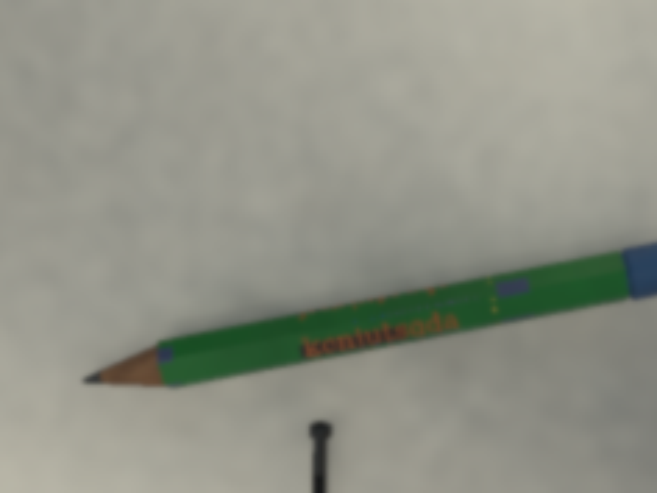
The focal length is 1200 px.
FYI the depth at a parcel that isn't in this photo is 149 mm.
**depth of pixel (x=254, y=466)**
It's about 238 mm away.

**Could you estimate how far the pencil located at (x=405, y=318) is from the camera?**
Close to 218 mm.

